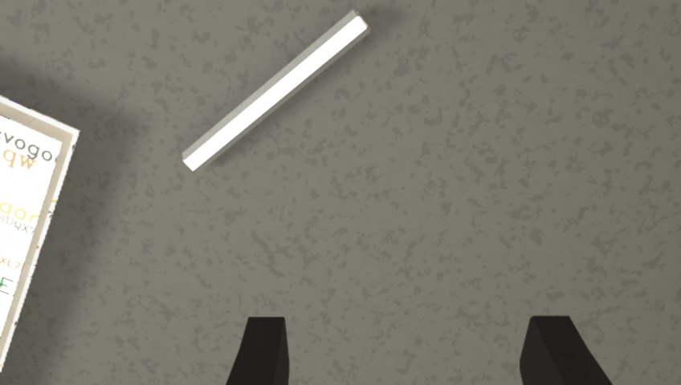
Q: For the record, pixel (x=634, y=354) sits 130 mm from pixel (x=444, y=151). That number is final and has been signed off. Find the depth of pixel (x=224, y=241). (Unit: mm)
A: 248 mm.
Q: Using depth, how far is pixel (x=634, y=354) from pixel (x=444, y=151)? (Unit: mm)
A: 130 mm.
